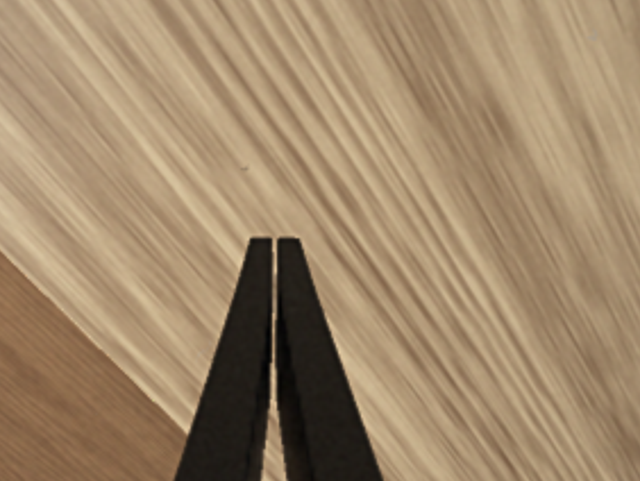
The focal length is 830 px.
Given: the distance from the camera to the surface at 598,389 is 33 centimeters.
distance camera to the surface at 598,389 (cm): 33
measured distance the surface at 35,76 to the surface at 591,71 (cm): 16
